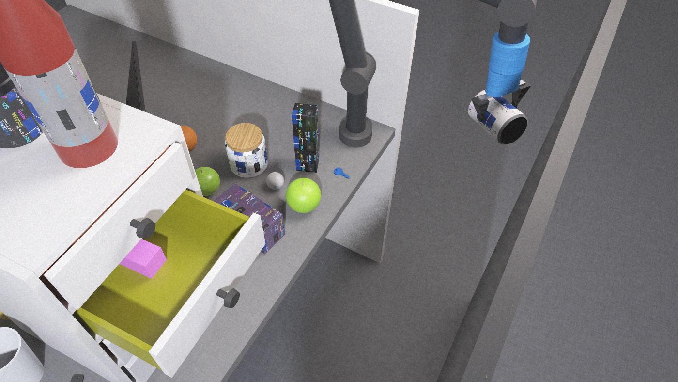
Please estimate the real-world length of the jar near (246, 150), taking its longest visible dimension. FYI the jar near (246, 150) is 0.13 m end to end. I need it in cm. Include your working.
True span = 13.0 cm (from the question)
So the length is 13.0 cm.
